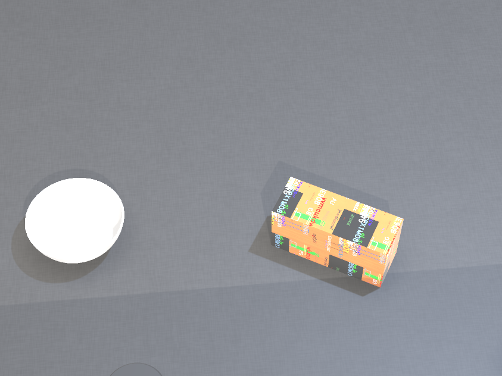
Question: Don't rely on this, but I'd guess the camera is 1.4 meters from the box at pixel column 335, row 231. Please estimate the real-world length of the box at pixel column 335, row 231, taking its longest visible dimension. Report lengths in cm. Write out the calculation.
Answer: Depth ≈ 135.7 cm
Edge pixels: (274, 207), (395, 254)
Apparent size = sqrt((395 - 274)^2 + (254 - 207)^2) = 130 px
Focal length ≈ 1000 px
Actual size = depth * apparent size / focal length = 135.7 * 130 / 1000 = 17.6 cm
